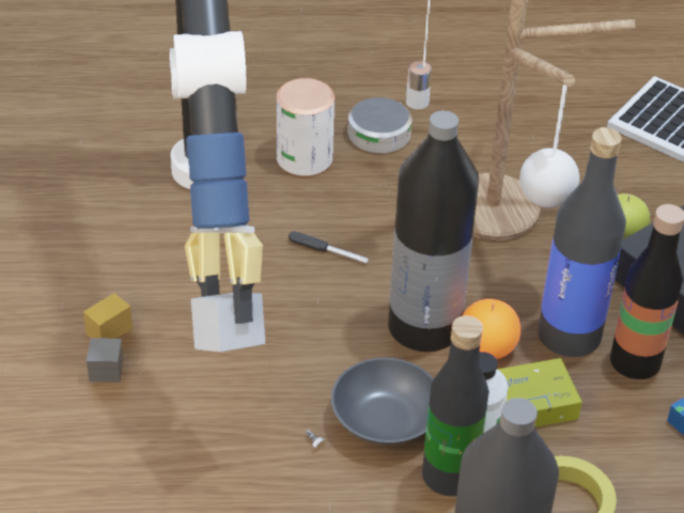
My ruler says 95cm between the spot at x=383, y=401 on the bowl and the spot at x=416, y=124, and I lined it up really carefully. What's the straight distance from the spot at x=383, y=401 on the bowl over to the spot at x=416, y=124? 95cm
